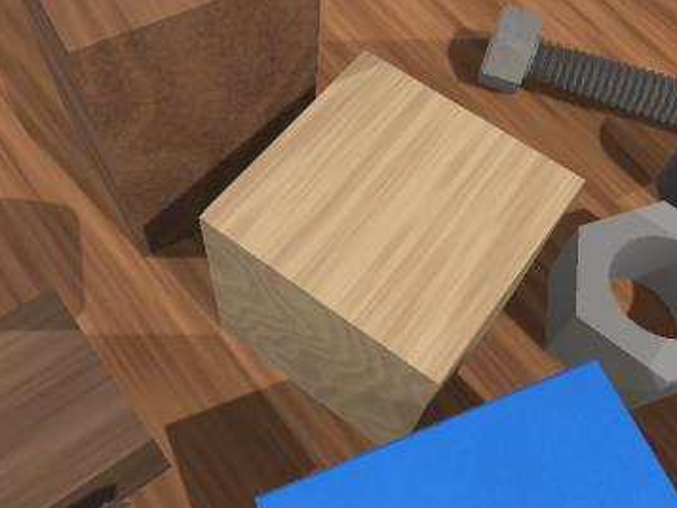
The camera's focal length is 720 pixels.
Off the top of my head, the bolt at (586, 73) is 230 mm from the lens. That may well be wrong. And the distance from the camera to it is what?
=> 195 mm
